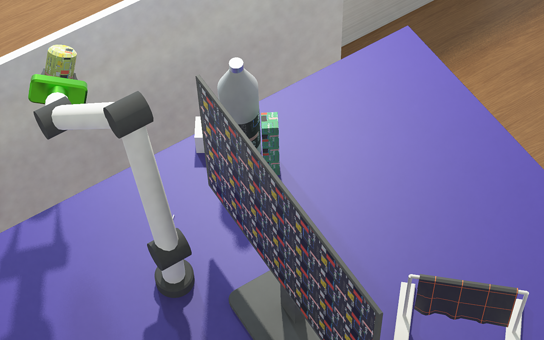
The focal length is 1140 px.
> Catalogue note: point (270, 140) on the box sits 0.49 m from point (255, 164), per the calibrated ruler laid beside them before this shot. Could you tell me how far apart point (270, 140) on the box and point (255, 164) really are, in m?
0.49 m
